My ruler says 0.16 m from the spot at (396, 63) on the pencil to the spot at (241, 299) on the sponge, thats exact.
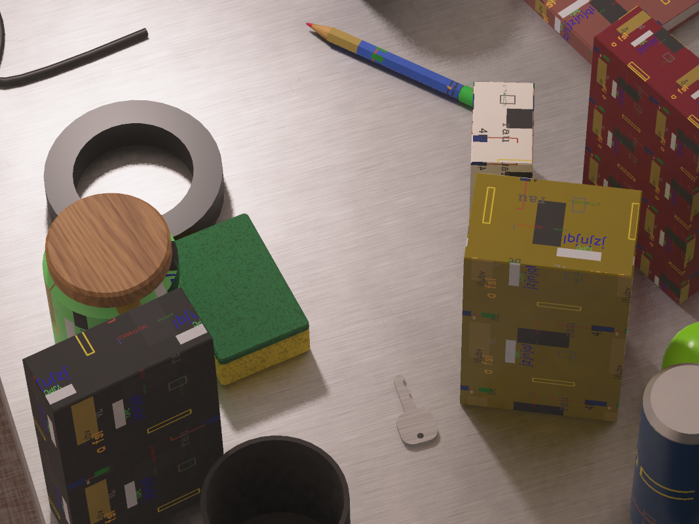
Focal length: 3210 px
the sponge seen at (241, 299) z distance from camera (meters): 1.44
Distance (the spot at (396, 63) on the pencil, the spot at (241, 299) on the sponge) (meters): 0.16
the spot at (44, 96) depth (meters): 1.53
